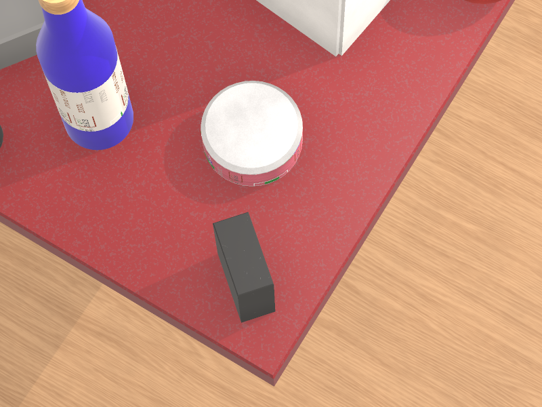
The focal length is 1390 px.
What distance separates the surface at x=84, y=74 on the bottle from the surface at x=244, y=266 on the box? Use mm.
~191 mm.
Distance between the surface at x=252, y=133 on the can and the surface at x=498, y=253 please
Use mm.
~795 mm.
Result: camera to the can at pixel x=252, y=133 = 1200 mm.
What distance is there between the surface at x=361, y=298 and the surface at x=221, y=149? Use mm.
~769 mm.
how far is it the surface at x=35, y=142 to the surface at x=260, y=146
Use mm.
~205 mm.
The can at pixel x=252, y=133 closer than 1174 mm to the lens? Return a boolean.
False
